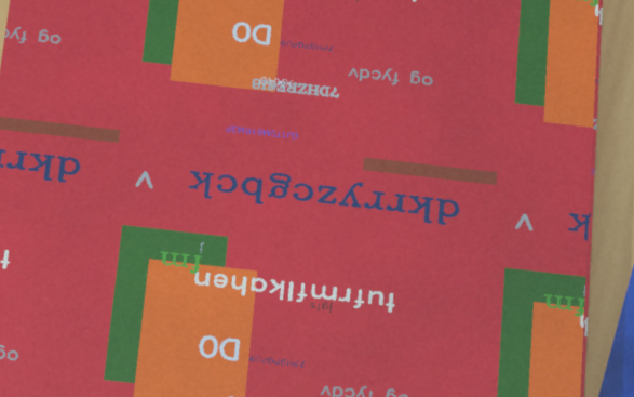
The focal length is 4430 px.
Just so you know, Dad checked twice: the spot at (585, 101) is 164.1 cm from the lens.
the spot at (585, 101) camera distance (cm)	164.1
